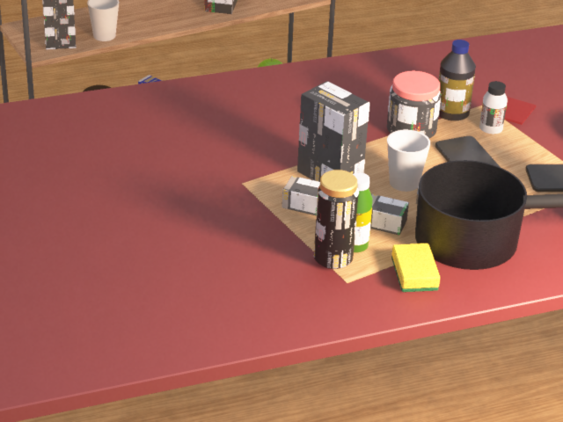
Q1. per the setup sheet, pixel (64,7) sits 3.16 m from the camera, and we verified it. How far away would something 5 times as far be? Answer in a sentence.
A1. That would be 15.8 m.

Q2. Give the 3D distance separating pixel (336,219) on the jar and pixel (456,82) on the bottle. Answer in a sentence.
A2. Taking depth into account, pixel (336,219) on the jar and pixel (456,82) on the bottle are 0.51 m apart.

